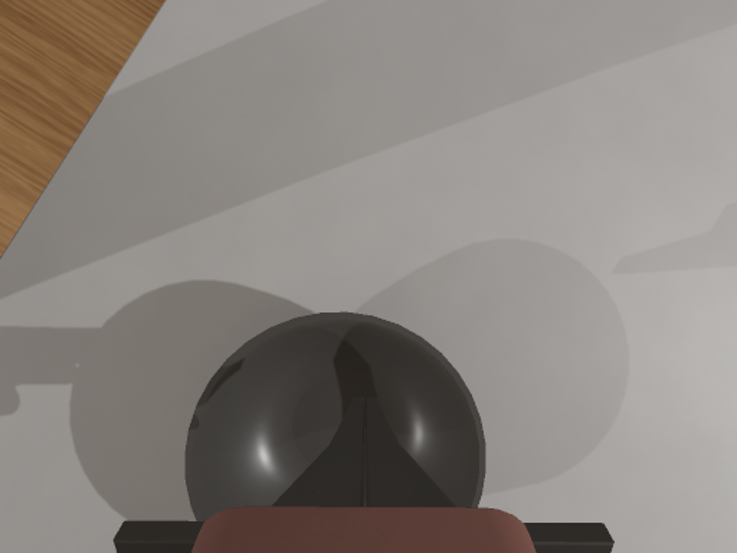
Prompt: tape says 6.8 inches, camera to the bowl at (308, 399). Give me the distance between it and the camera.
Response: 6.8 inches.

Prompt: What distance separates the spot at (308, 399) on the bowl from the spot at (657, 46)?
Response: 8.1 inches.

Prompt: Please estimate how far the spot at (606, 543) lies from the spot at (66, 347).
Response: 7.5 inches.

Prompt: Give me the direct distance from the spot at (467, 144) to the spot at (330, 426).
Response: 5.1 inches.

